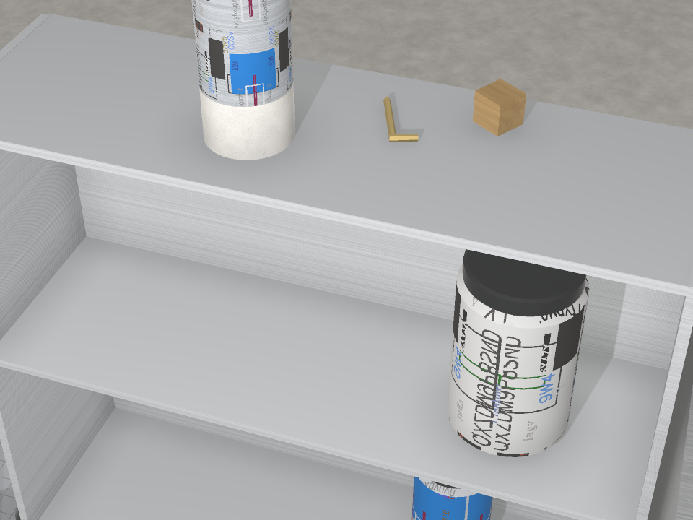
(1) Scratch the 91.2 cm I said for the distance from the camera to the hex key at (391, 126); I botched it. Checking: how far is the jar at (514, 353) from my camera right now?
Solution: 81.9 cm
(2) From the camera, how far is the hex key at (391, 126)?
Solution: 82.6 cm
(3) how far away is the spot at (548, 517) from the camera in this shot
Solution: 110.5 cm
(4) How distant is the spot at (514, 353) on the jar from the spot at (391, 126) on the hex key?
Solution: 16.9 cm
